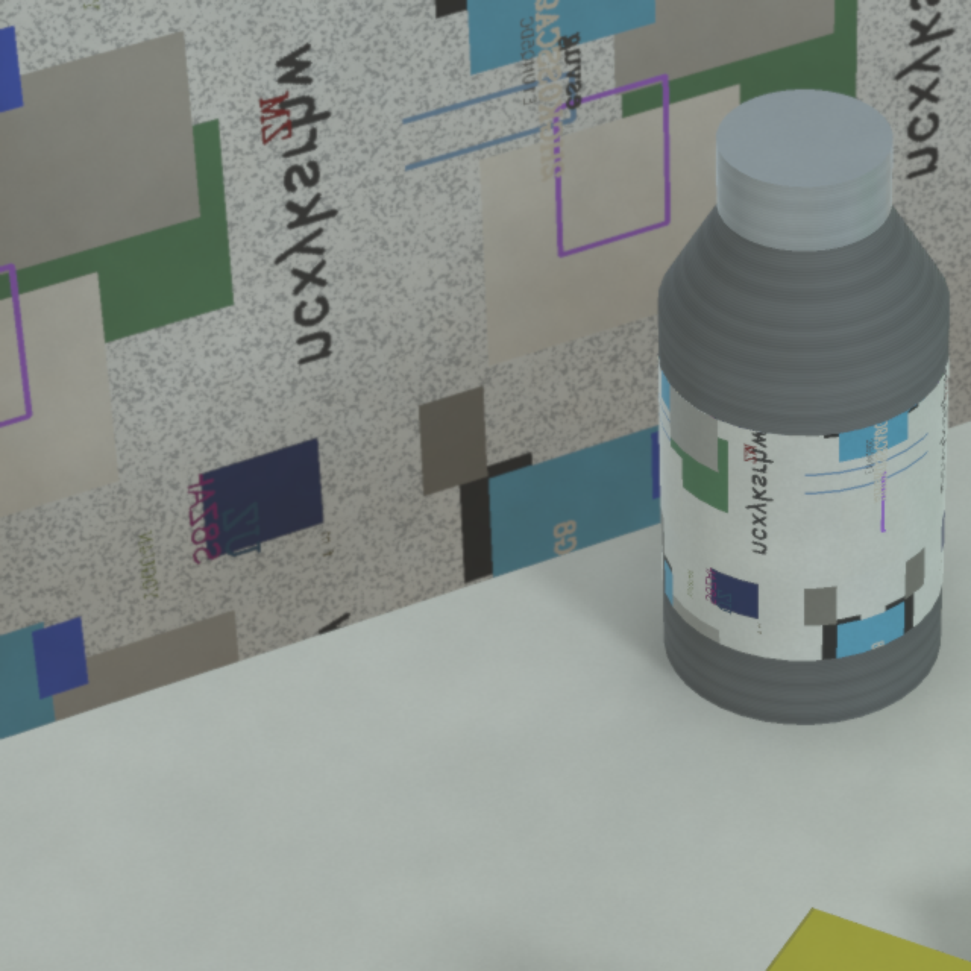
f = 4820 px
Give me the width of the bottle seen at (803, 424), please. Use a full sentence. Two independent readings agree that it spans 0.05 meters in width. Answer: The width of the bottle seen at (803, 424) is 0.05 meters.
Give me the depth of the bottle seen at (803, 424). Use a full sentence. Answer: The depth of the bottle seen at (803, 424) is 0.818 meters.
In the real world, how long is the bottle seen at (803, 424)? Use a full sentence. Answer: The span of the bottle seen at (803, 424) along its longest direction is 0.116 meters.
